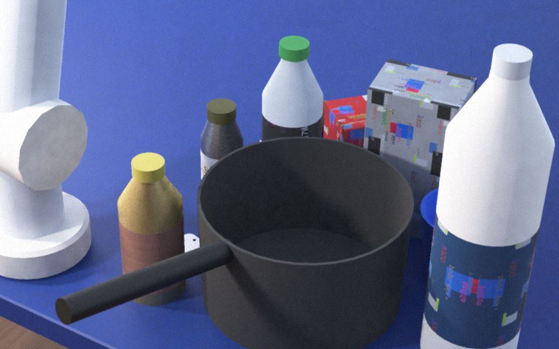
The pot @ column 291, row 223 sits 117.7 centimeters from the camera.
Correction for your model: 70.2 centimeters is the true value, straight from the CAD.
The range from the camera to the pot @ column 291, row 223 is 70.2 centimeters.
